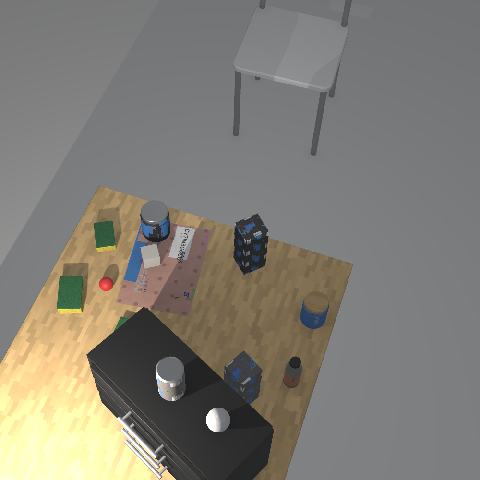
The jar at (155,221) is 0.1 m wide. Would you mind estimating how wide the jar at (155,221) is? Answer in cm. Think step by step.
Physical size = 10.0 cm (as stated)
Answer: 10.0 cm
